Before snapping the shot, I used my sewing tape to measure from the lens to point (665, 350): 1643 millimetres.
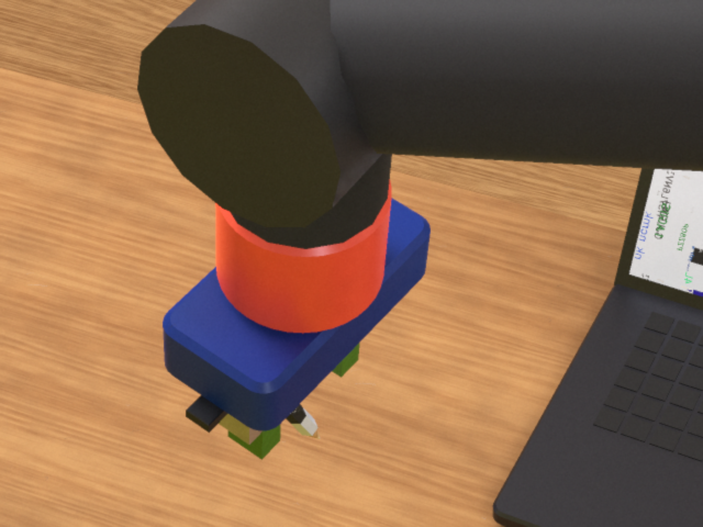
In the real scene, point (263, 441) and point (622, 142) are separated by 378 millimetres, point to point.
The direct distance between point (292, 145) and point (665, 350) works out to 852 millimetres.
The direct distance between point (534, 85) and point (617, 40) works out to 43 millimetres.
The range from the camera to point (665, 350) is 1643 millimetres.
